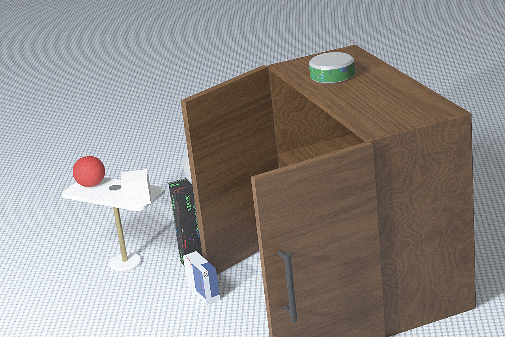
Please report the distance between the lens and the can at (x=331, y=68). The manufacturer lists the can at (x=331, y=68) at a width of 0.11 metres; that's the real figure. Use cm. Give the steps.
Actual span: about 11.0 cm (from the question)
Endpoints: (309, 70), (353, 66)
Span in the image = sqrt((353 - 309)^2 + (70 - 66)^2) = 44 px
Focal length: about 1120 px
Depth = focal length * actual span / span in the image = 1120 * 11.0 / 44 = 280.0 cm
